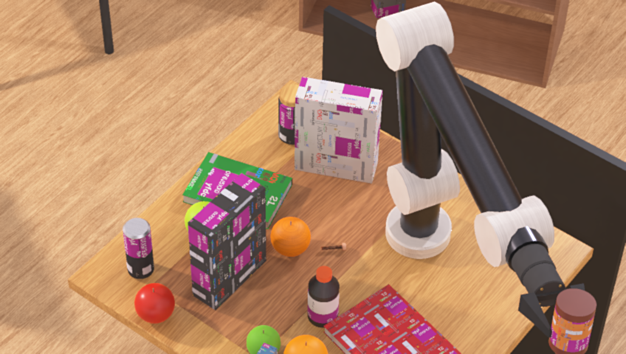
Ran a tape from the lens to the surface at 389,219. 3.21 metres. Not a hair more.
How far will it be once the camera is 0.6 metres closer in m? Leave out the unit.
2.61

